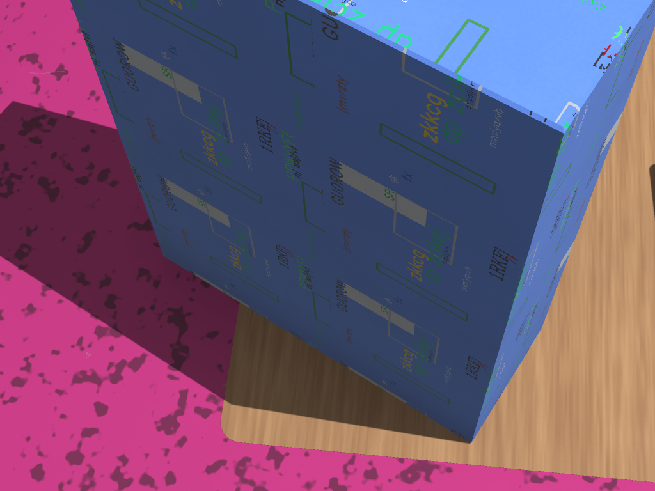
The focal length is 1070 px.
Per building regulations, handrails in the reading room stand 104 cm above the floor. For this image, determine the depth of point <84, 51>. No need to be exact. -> Its depth is about 49 cm.
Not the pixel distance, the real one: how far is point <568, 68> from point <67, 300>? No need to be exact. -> Approximately 27 cm.
